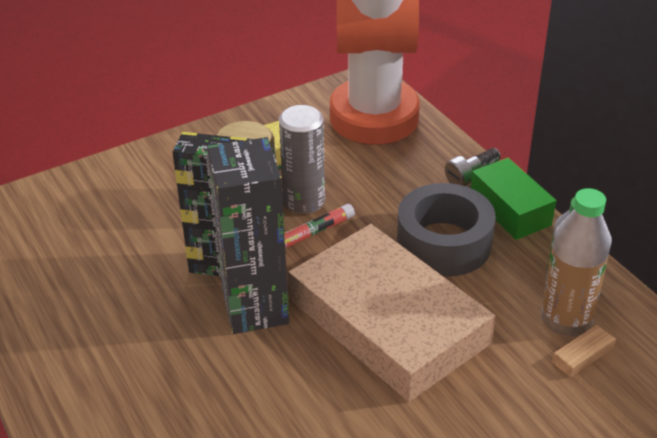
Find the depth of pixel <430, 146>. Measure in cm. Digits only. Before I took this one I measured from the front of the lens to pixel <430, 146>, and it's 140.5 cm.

140.5

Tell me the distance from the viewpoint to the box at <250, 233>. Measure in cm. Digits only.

105.8

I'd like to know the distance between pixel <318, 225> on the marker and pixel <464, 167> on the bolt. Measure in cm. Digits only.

20.5

